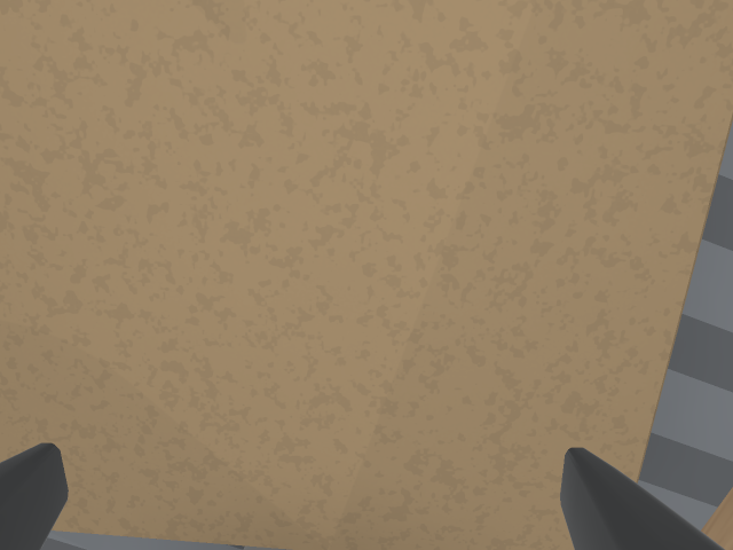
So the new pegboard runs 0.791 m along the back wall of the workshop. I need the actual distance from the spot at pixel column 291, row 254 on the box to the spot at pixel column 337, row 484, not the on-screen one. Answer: About 0.062 m.
